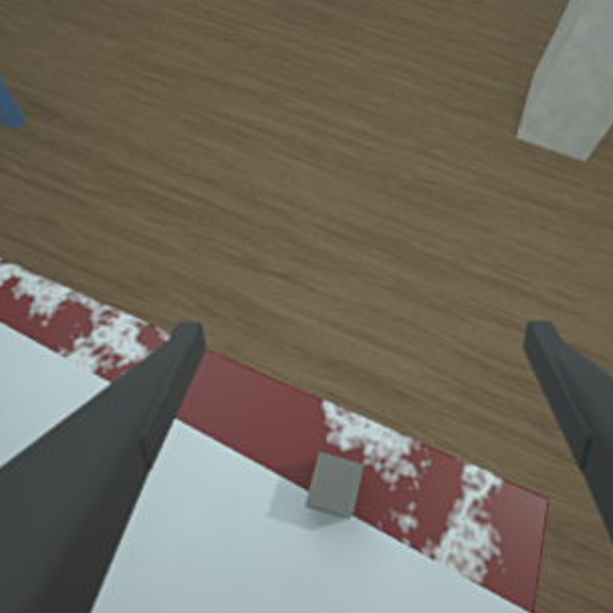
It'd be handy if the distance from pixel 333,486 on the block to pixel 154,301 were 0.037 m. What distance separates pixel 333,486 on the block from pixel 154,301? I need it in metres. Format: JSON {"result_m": 1.185}
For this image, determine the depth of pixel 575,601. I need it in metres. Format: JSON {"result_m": 1.11}
